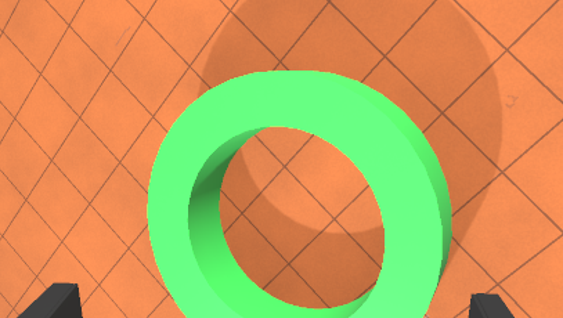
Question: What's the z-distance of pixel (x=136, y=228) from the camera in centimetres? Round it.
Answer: ~26 cm.

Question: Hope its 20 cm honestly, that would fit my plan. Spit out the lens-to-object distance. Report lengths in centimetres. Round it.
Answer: ~26 cm.

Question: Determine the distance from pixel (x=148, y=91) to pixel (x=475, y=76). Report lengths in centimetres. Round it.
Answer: ~13 cm.

